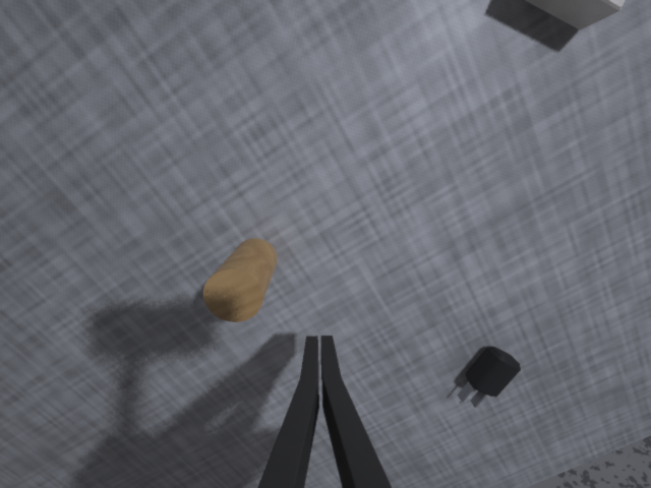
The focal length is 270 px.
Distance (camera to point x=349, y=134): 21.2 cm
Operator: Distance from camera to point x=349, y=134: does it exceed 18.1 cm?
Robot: yes
